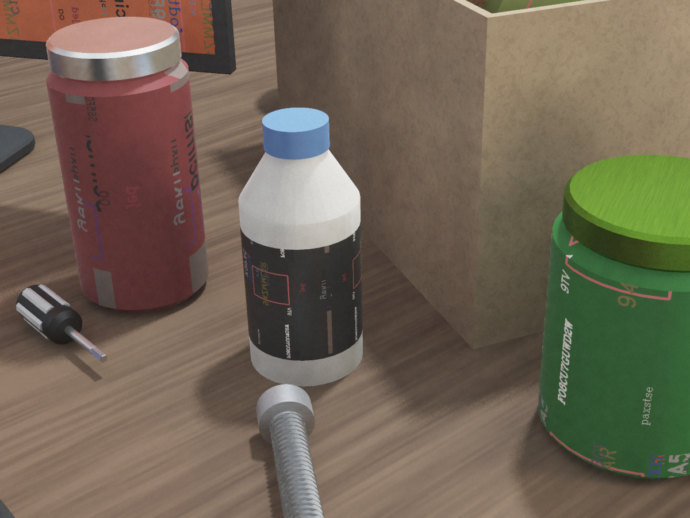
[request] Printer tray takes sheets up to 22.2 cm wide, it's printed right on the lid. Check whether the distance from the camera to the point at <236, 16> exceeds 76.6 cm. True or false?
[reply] True
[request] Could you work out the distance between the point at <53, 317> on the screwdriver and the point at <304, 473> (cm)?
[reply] 18
